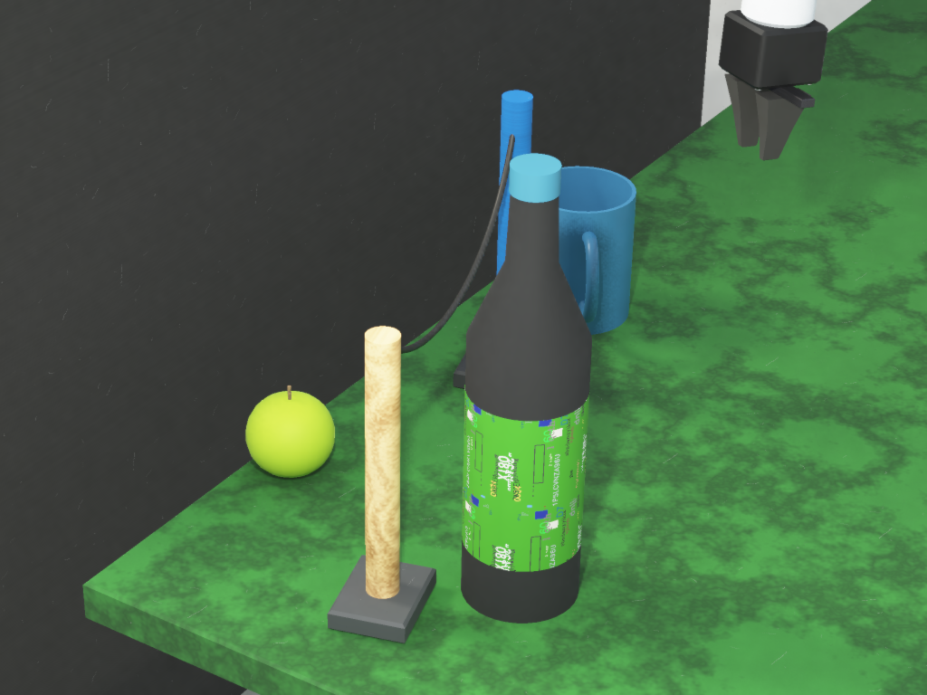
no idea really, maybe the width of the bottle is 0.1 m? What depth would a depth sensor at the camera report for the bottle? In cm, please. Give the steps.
True span ~ 7.4 cm
Edge pixels: (465, 386), (588, 390)
Span in the image = sqrt((588 - 465)**2 + (390 - 386)**2) = 123 px
Focal length ~ 2270 px
Depth = focal length * true span / span in the image = 2270 * 7.4 / 123 = 136.6 cm
